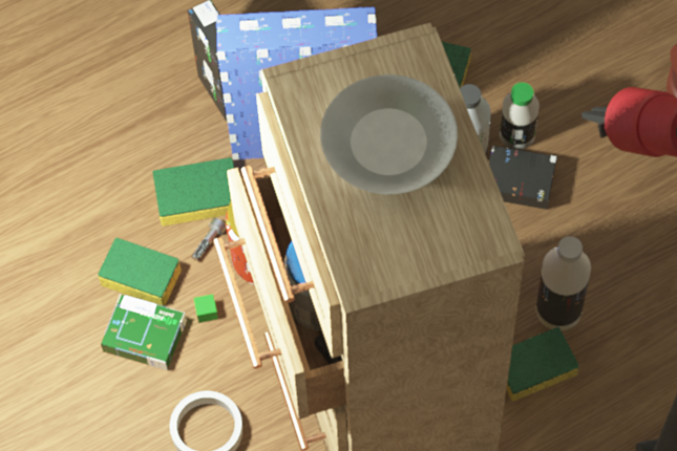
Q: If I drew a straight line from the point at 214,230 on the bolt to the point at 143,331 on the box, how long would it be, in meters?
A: 0.18
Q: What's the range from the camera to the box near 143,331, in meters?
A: 2.66
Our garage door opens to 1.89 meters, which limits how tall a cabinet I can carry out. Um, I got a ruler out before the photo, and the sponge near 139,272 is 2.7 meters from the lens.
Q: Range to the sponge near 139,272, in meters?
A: 2.7
